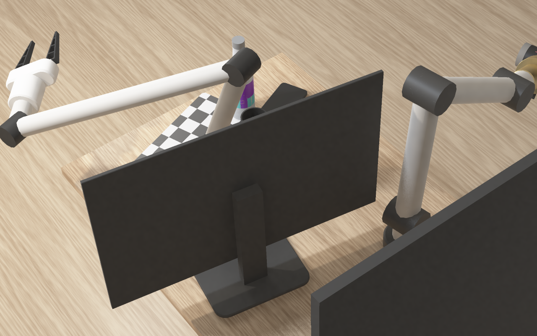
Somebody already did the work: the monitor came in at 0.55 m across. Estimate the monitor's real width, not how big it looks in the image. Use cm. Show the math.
Actual size: about 55.0 cm, as given
There's nothing to calculate: the width is 55.0 cm.
